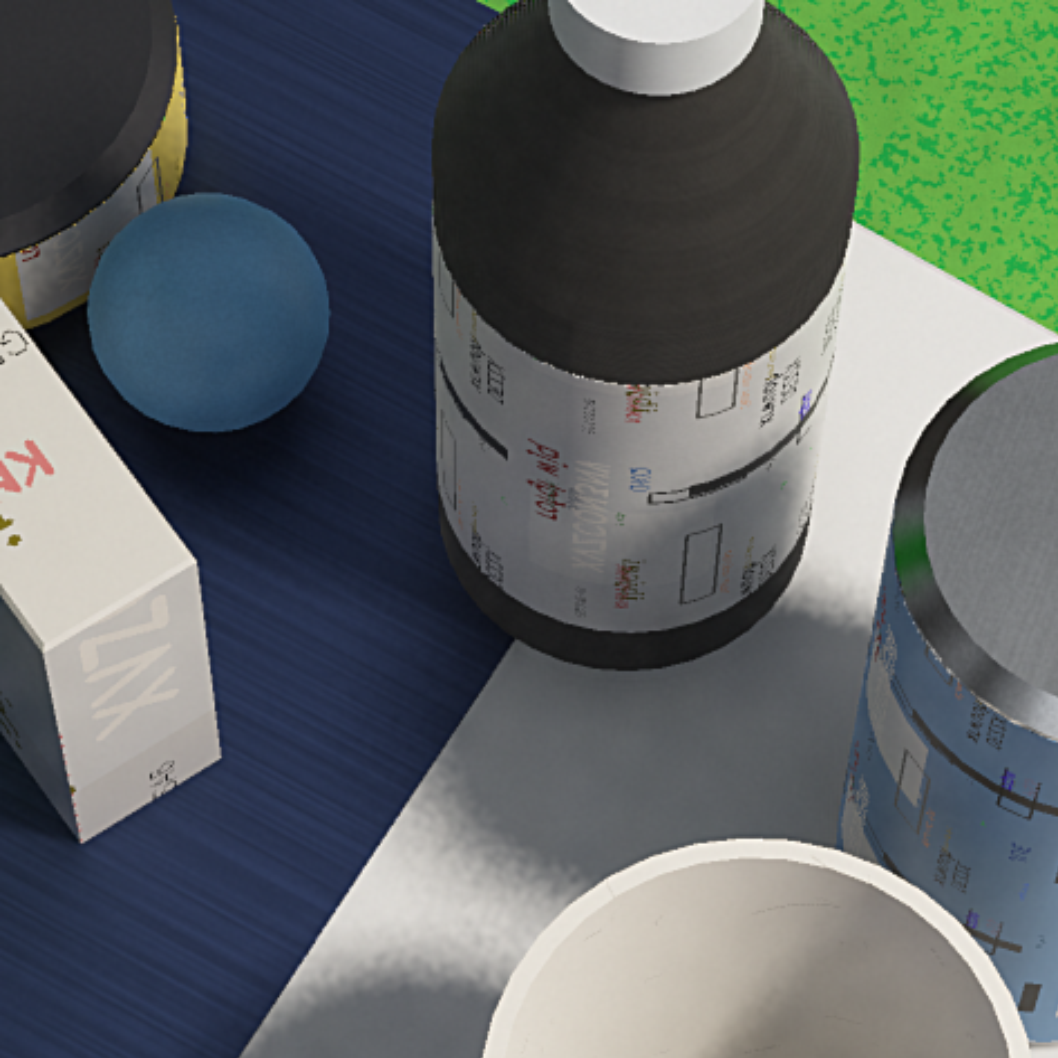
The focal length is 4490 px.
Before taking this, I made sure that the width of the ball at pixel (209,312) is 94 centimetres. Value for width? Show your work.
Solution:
94 centimetres can't be right, so I'll go by the picture.
Depth ≈ 74.0 cm
Edges: (88, 312), (327, 312)
Size in the image = 327 − 88 = 239 px
Real size = depth × size in the image / focal length = 74.0 × 239 / 4490 = 3.9 cm
